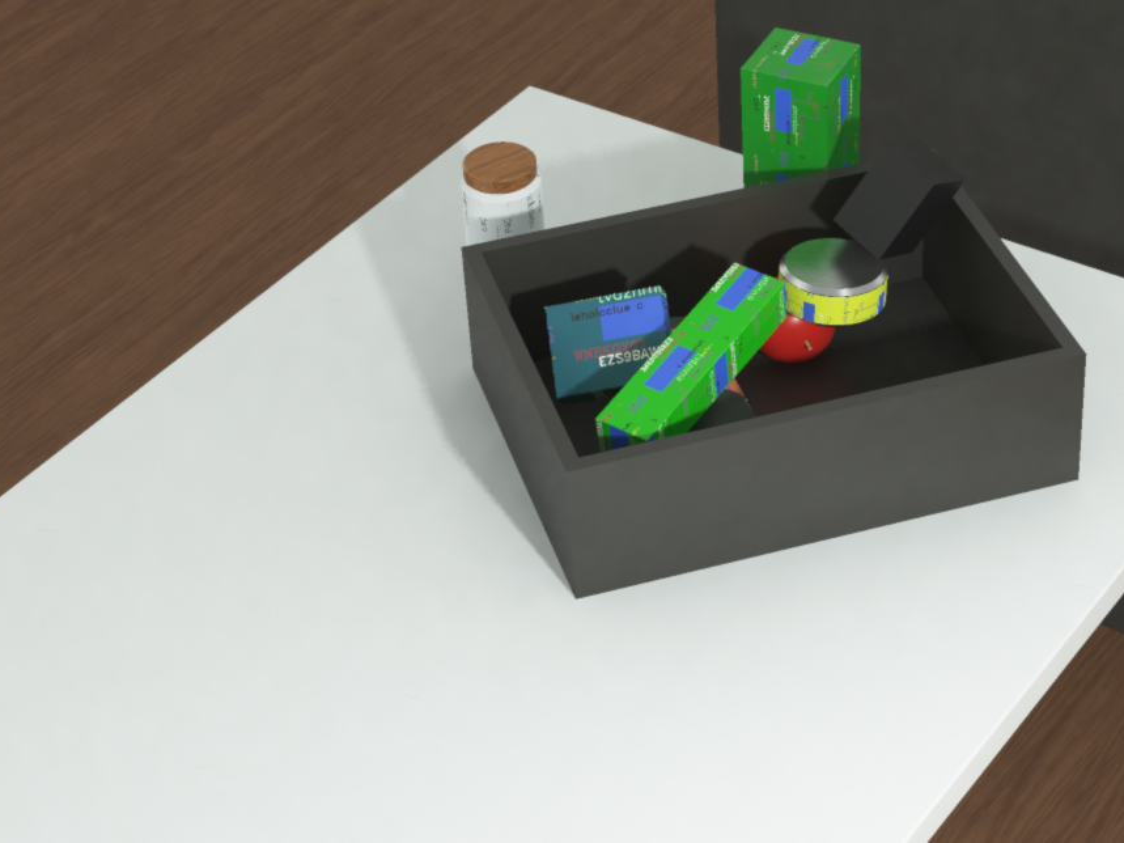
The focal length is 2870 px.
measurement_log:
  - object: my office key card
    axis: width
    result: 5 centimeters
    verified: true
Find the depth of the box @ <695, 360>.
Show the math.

True size ≈ 5.7 cm
Edges: (663, 341), (720, 392)
Size in the image = √((720 − 663)² + (392 − 341)²) = 76 px
Depth = focal length × true size / size in the image = 2870 × 5.7 / 76 = 215.2 cm
